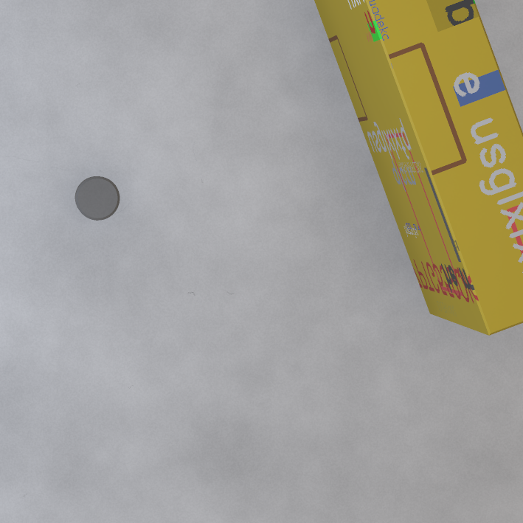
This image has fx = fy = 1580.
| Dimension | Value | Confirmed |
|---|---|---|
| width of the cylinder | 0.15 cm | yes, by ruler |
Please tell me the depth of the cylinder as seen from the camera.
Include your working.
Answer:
0.15 cm can't be right, so I'll go by the picture.
Real span ~ 1.9 cm
Opposite edges: (75, 198), (119, 198)
Apparent span = 119 - 75 = 44 px
Depth = focal length * real span / apparent span = 1580 * 1.9 / 44 = 68.2 cm
